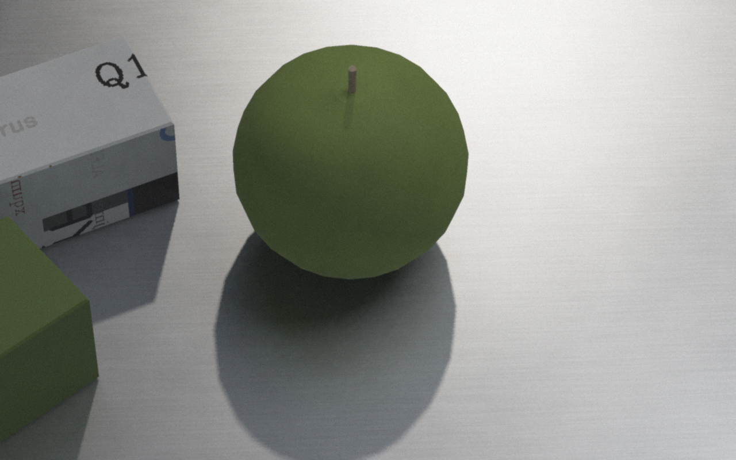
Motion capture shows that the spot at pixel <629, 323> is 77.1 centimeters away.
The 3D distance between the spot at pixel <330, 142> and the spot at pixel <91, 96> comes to 9.1 centimeters.
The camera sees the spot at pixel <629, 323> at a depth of 77.1 centimeters.
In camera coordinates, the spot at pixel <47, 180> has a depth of 76 centimeters.
